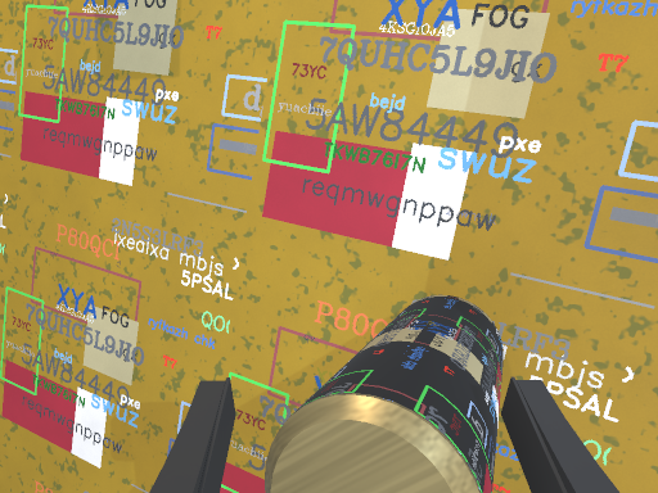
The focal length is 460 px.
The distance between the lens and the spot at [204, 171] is 27 centimeters.
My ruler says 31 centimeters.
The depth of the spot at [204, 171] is 31 centimeters.
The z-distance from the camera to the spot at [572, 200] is 23 centimeters.
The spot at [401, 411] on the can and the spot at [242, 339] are 21.1 centimeters apart.
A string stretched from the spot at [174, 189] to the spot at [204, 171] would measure 2.9 centimeters.
